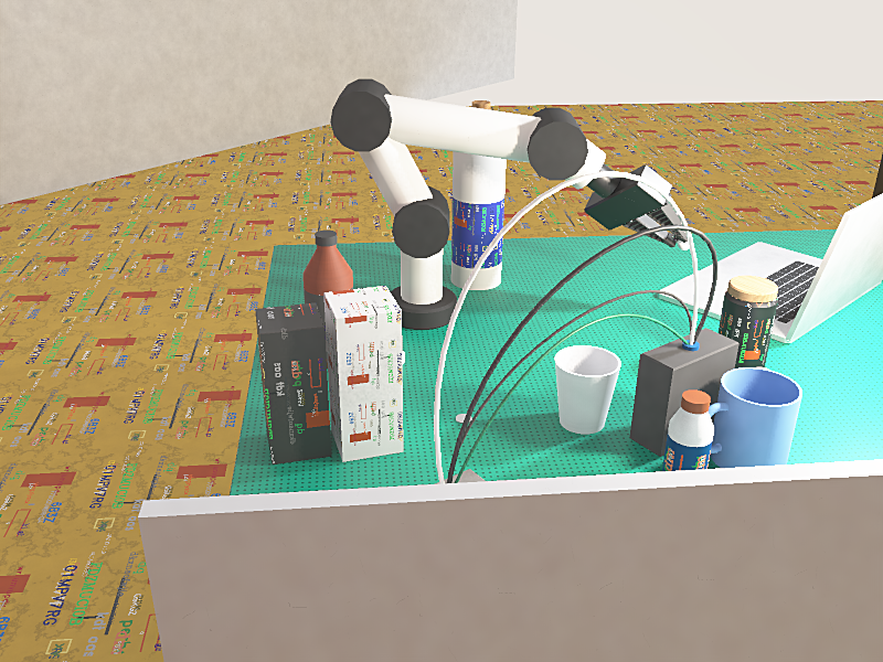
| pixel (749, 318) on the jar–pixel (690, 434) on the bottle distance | 32 cm |
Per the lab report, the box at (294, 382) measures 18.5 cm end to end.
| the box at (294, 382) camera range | 100.7 cm |
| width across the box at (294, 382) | 7.2 cm |
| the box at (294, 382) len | 18.5 cm |
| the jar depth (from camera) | 120.8 cm |
